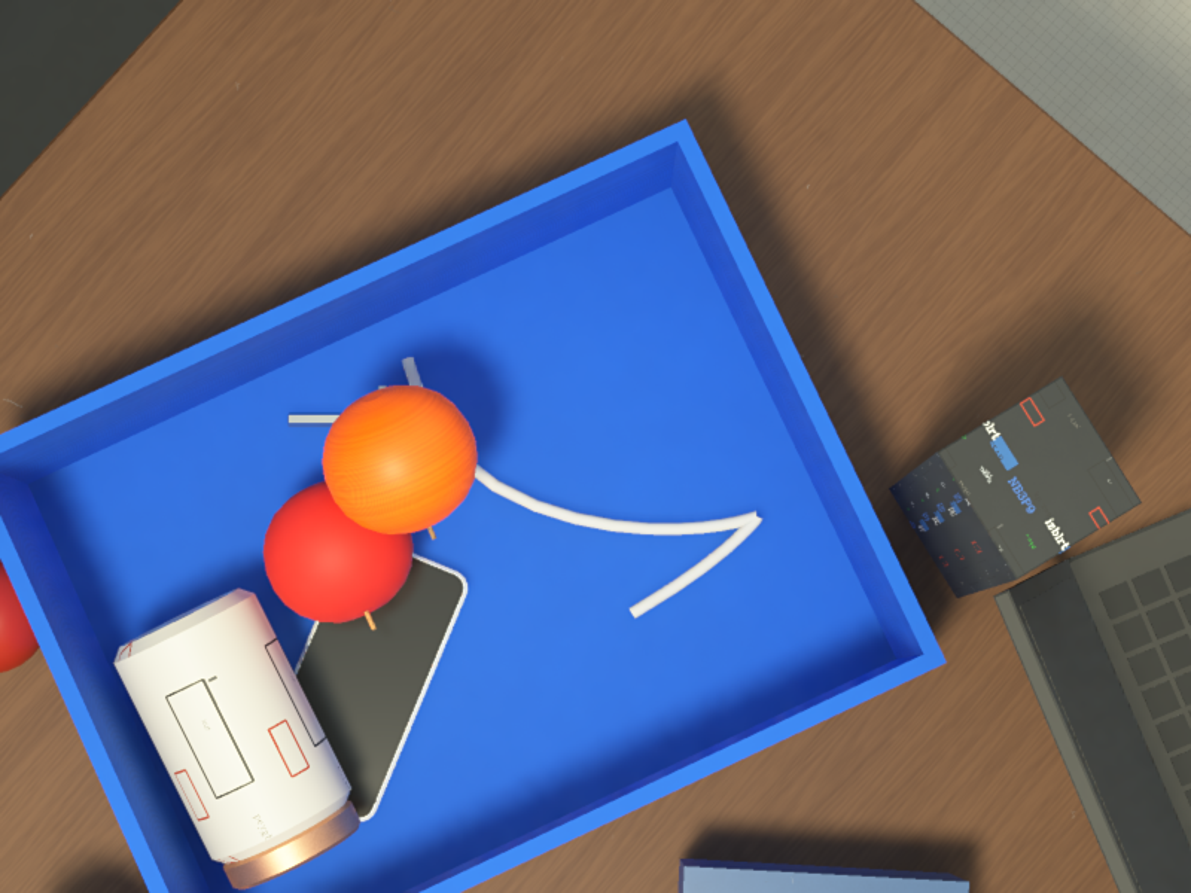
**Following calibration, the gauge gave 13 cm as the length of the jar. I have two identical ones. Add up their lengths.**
26 cm

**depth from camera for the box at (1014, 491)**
114 cm

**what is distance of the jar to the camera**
123 cm

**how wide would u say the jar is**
7 cm

